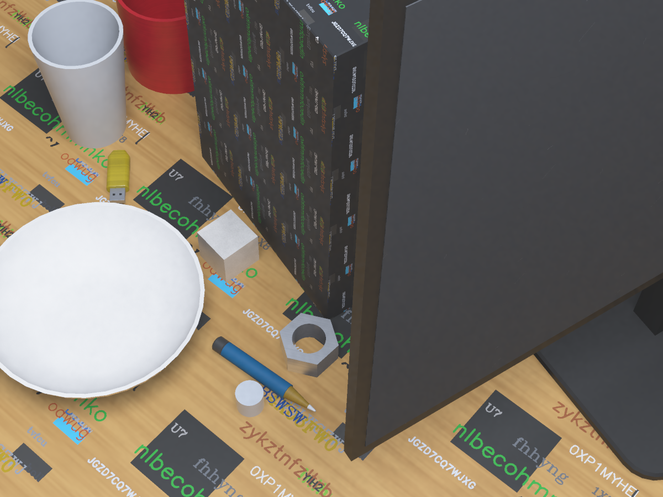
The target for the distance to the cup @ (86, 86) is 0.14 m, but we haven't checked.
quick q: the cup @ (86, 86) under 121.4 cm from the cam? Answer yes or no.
yes
